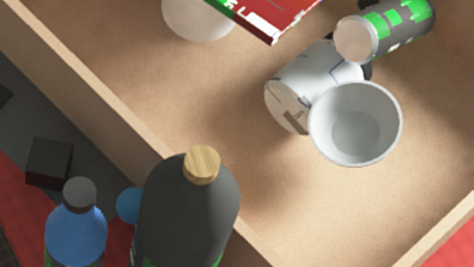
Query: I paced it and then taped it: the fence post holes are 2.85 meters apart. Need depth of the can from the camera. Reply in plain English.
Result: 1.35 meters, roughly.
